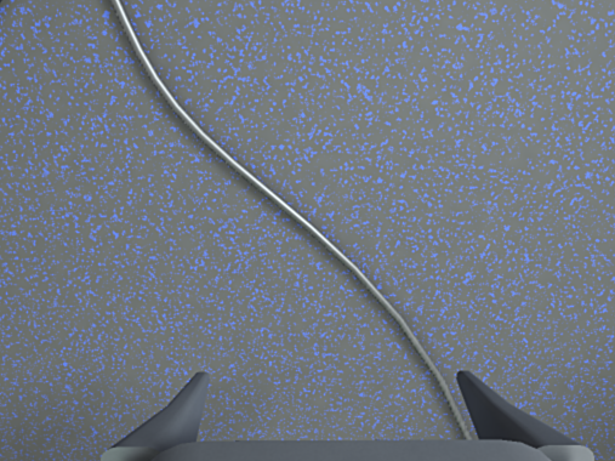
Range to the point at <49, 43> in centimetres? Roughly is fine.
About 20 centimetres.
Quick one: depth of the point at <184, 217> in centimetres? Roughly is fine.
That's 23 centimetres.
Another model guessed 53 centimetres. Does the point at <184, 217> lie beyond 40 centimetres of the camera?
no
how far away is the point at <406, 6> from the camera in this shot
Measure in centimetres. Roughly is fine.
Around 20 centimetres.
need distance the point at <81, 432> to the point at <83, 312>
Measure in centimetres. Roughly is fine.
roughly 9 centimetres
